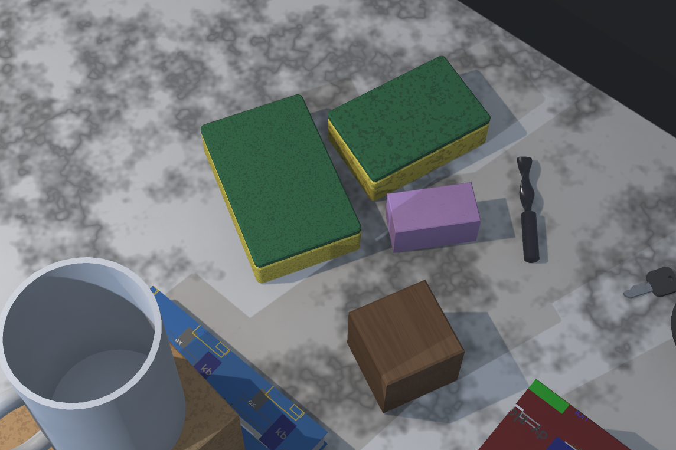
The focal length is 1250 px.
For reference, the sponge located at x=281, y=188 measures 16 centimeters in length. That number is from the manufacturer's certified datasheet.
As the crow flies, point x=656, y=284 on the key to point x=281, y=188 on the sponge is 35 centimeters.
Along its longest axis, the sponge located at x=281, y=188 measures 16 centimeters.
